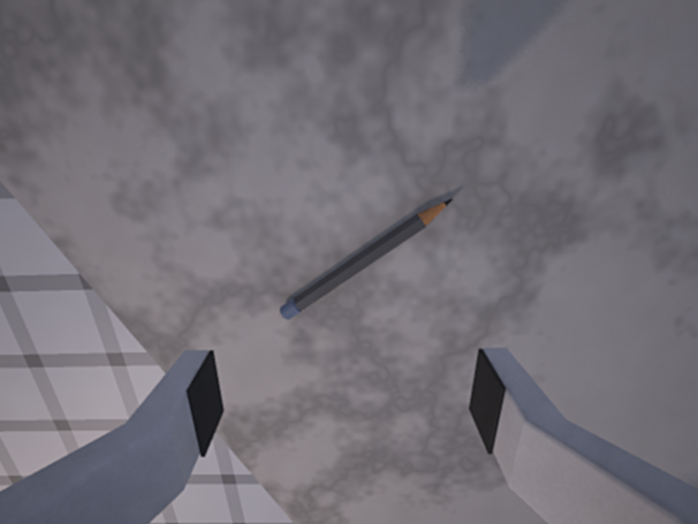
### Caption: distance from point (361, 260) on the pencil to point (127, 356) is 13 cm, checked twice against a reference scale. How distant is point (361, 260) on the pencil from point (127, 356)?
I'll go with the given 13 cm.

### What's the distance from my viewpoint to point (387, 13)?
The depth is 12.2 cm.

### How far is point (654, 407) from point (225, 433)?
I get 22.5 cm.

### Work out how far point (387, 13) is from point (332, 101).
I get 3.4 cm.

